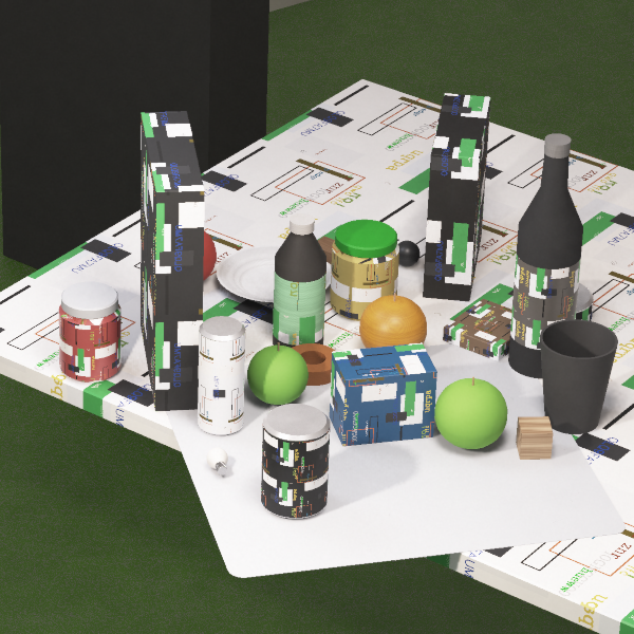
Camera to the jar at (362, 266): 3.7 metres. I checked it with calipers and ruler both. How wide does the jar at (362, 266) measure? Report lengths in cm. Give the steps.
Distance from the camera ≈ 370.0 cm, as given
Opposite edges: (331, 268), (397, 271)
Size in the image = √((397 - 331)² + (271 - 268)²) = 66 px
Focal length ≈ 3020 px
Actual size = distance from the camera × size in the image / focal length = 370.0 × 66 / 3020 = 8.1 cm
